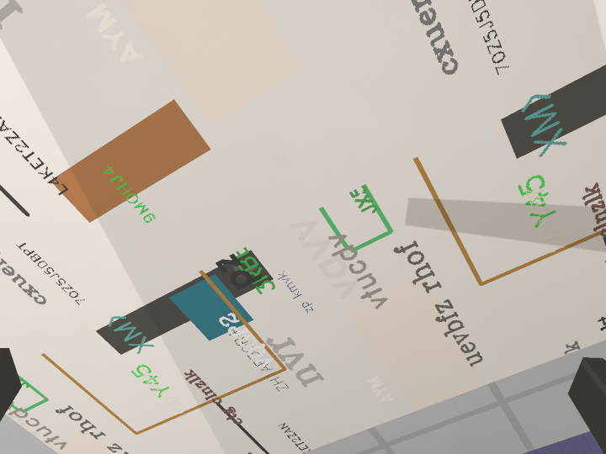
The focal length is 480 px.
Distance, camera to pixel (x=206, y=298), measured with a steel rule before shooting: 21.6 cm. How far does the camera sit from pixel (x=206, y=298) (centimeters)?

21.6 cm.

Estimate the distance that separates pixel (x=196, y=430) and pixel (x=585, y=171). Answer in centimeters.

~22.5 cm.

